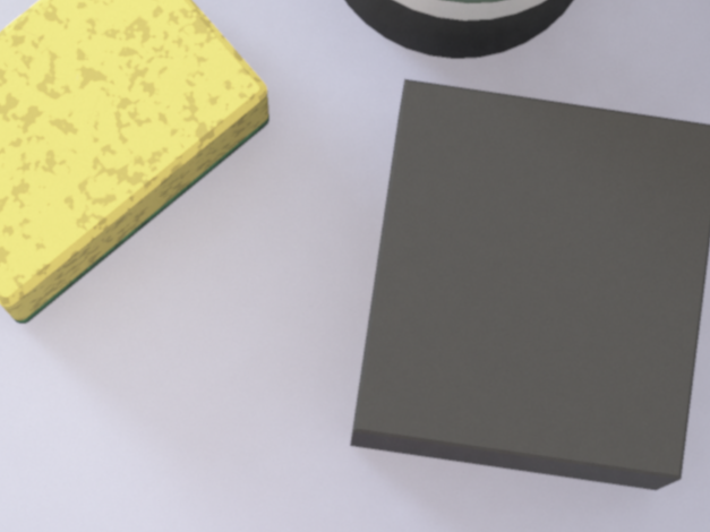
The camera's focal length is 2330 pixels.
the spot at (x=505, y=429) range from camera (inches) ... 22
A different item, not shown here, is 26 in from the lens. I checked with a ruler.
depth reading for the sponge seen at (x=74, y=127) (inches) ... 23
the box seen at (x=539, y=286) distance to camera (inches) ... 23
